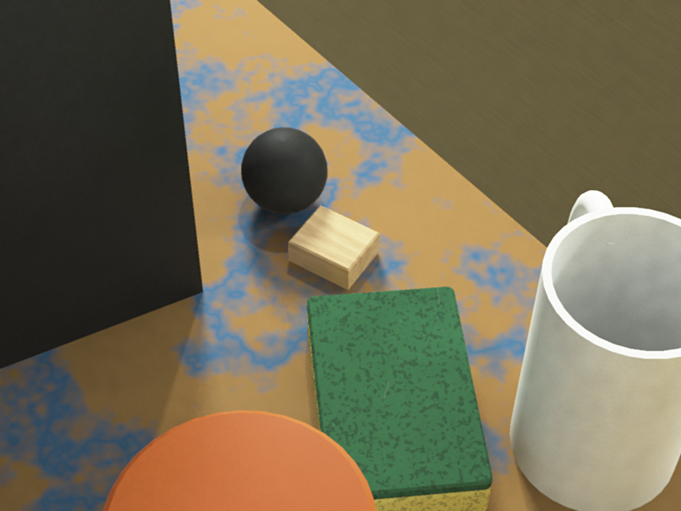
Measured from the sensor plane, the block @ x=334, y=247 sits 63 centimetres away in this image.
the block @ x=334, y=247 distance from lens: 63 centimetres
